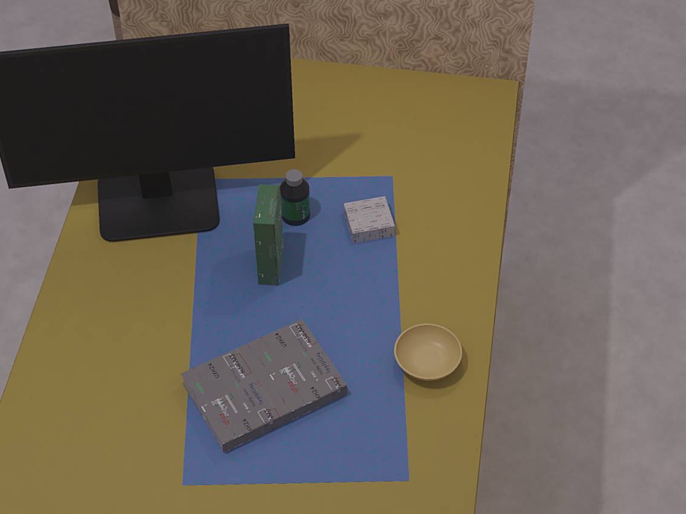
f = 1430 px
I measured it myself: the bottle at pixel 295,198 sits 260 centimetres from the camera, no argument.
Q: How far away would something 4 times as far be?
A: 1040 centimetres
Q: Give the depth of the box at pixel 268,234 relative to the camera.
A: 246 centimetres
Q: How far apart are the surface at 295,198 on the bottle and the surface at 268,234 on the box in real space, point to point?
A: 16 centimetres
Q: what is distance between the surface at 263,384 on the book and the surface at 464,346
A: 36 centimetres
